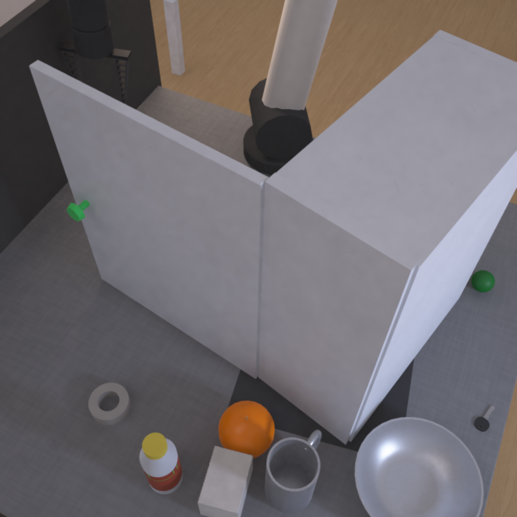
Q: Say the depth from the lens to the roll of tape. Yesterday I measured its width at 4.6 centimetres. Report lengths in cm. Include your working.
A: Real span: about 4.6 cm (as stated)
Edges: (91, 413), (128, 394)
Span in the image = sqrt((128 - 91)^2 + (413 - 394)^2) = 42 px
Focal length: about 600 px
Depth = focal length * real span / span in the image = 600 * 4.6 / 42 = 65.7 cm
